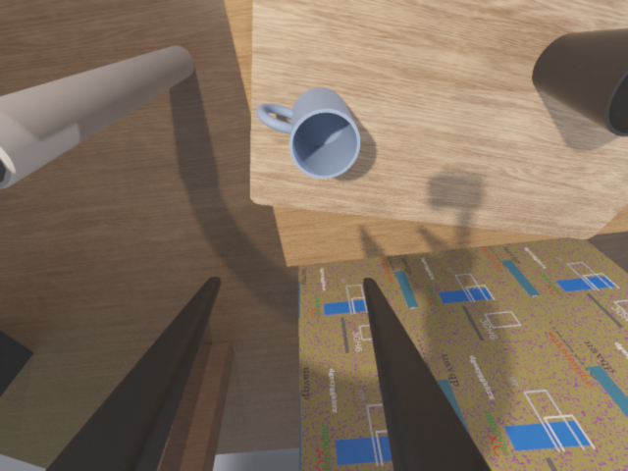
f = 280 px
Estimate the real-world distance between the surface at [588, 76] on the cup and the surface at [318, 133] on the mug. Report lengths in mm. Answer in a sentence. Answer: Between the surface at [588, 76] on the cup and the surface at [318, 133] on the mug, the distance is 256 millimeters.
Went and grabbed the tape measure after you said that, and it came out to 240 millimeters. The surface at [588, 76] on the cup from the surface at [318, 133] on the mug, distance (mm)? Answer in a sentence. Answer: Measured point to point, the surface at [588, 76] on the cup and the surface at [318, 133] on the mug are 240 millimeters apart.
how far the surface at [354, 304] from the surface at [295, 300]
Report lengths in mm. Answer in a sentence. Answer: A straight line from the surface at [354, 304] to the surface at [295, 300] would be 1017 millimeters long.
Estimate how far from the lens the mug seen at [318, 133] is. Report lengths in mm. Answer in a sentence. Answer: Seen from the camera, the mug seen at [318, 133] lies at a depth of 321 millimeters.
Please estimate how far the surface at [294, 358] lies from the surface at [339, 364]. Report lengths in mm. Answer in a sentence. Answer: The 3D distance between the surface at [294, 358] and the surface at [339, 364] comes to 1663 millimeters.
